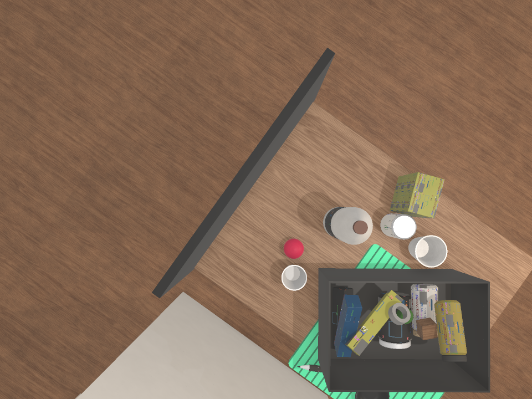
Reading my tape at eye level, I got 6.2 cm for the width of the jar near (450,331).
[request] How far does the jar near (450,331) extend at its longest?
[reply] 14.9 cm
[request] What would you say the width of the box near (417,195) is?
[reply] 11.8 cm
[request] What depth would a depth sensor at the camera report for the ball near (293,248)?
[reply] 131.4 cm
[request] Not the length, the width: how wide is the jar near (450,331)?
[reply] 6.2 cm
